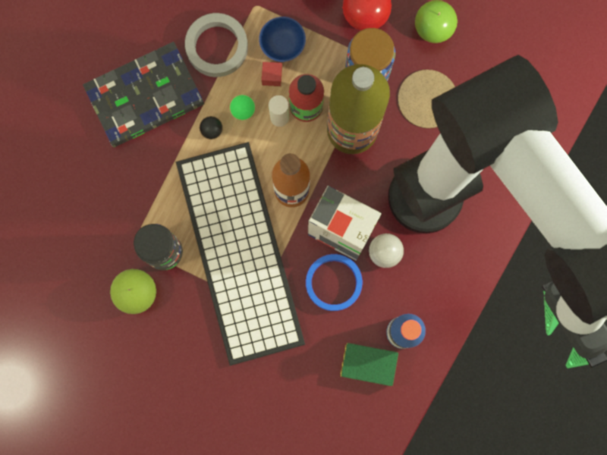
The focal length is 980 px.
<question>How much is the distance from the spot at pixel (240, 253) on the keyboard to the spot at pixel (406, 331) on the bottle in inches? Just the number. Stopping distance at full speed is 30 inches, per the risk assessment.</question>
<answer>12.7</answer>
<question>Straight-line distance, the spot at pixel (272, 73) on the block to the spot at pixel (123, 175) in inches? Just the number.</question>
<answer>12.1</answer>
